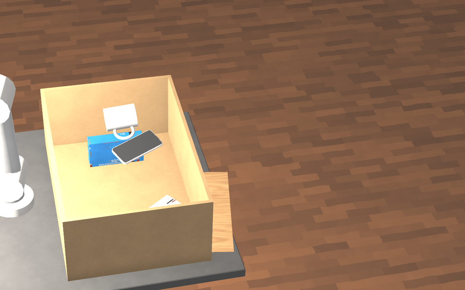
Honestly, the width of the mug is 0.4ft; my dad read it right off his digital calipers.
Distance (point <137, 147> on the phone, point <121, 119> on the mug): 0.4ft
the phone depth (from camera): 13.2ft
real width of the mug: 0.4ft
